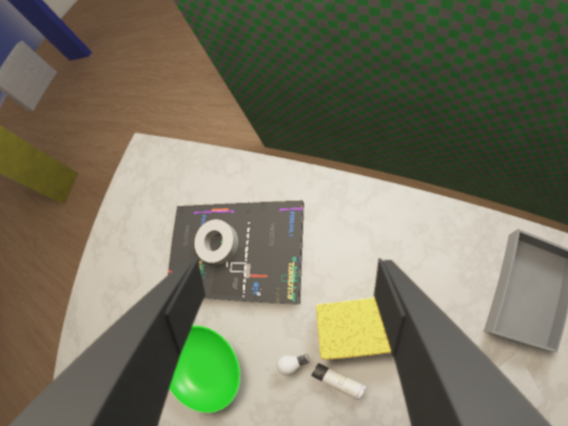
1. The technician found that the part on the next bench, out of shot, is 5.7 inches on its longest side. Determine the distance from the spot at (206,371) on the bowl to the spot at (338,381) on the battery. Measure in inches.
7.7
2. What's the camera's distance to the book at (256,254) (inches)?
17.1
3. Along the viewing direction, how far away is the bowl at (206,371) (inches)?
16
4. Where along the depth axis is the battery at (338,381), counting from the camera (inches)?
13.5
